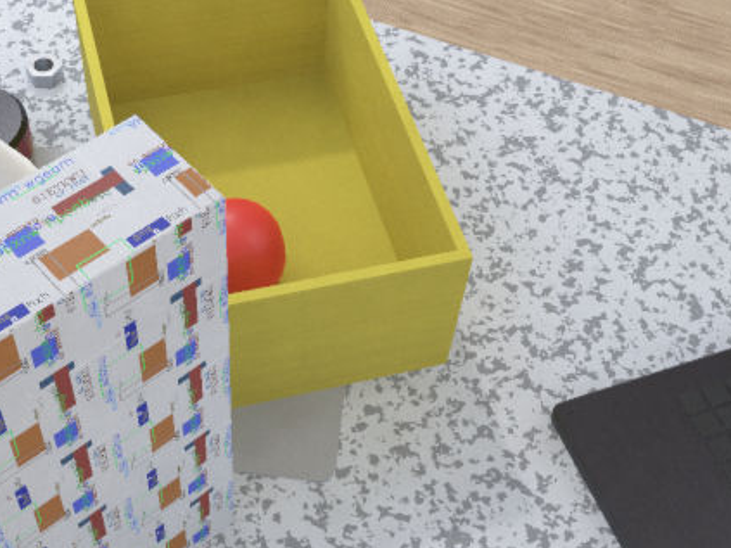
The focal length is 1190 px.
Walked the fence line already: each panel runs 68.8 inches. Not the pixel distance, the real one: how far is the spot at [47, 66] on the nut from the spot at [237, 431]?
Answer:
~14.7 inches
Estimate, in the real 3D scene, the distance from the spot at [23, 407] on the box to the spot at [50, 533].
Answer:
~4.5 inches
